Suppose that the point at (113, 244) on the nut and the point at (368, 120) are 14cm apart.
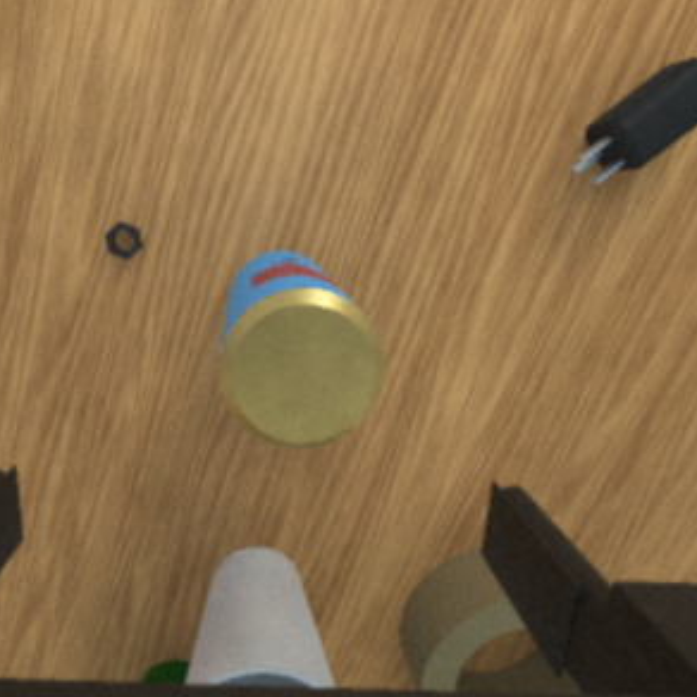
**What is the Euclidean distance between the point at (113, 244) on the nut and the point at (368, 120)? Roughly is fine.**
14cm.

